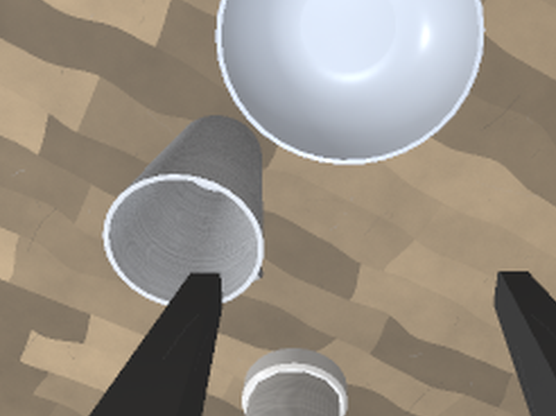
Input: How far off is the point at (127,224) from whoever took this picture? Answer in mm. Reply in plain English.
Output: It's 365 mm away.
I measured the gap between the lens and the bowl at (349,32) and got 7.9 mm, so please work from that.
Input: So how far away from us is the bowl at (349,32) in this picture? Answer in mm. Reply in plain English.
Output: It looks closer to 380 mm, so I'd double-check that 7.9 mm.
